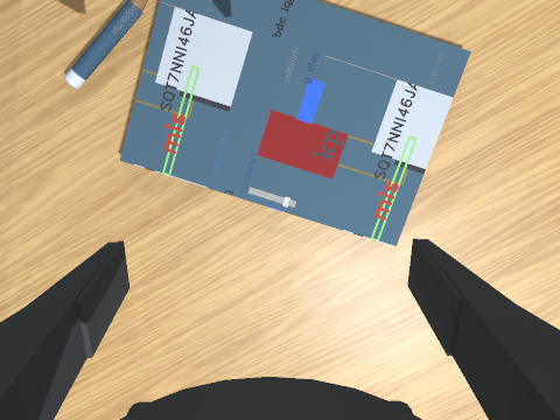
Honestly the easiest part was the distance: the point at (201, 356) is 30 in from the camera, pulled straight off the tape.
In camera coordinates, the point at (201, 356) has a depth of 30 in.
